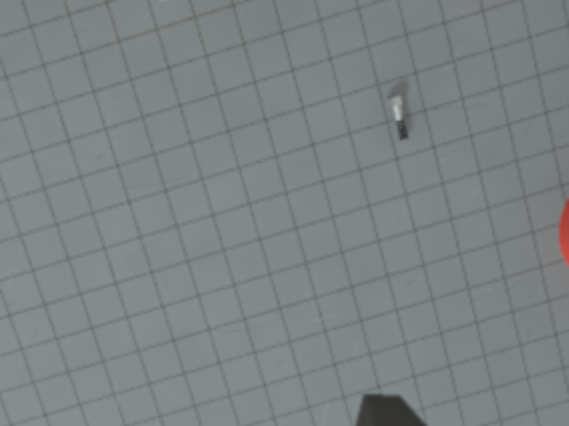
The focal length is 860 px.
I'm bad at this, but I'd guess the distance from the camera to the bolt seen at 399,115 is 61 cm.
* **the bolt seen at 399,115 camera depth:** 58 cm
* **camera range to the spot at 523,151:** 61 cm
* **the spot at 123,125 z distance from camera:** 56 cm
